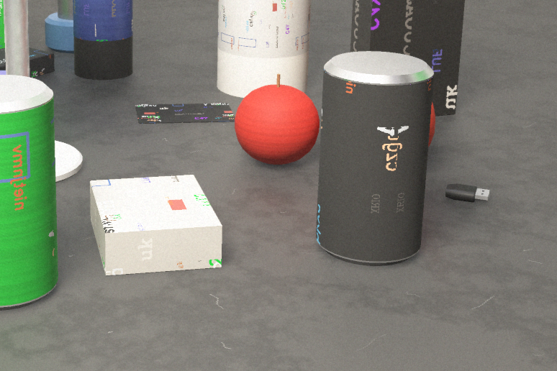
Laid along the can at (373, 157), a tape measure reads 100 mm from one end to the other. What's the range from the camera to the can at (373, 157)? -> 480 mm.
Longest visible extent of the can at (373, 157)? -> 100 mm.
